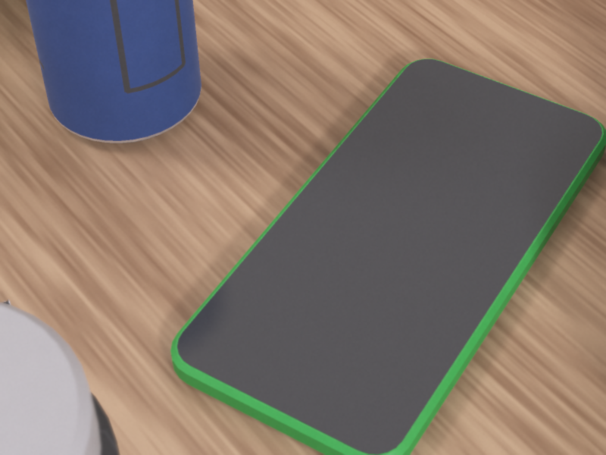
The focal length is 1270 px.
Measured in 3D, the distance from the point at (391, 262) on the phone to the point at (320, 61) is 0.105 m.
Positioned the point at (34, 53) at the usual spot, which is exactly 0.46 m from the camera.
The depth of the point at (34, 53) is 0.46 m.
